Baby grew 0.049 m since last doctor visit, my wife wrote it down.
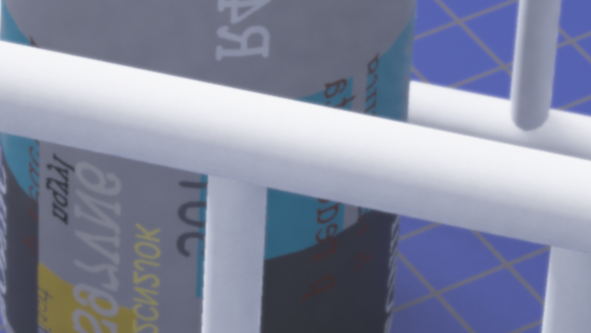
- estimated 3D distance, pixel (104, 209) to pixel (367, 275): 0.054 m
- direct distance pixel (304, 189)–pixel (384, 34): 0.2 m
